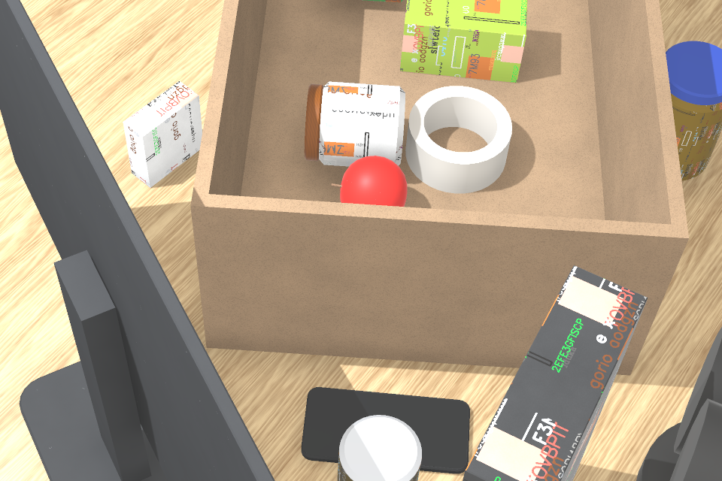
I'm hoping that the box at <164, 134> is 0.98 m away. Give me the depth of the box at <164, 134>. 1.256 m
